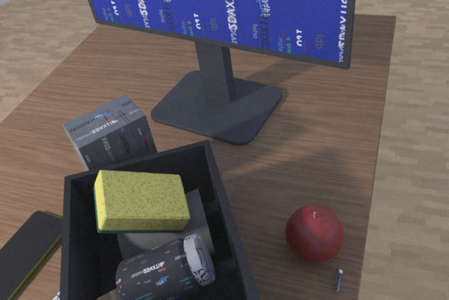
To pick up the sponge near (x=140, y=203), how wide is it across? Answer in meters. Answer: Just about 0.073 m.
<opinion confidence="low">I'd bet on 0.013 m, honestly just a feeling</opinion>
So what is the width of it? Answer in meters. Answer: 0.073 m or so.
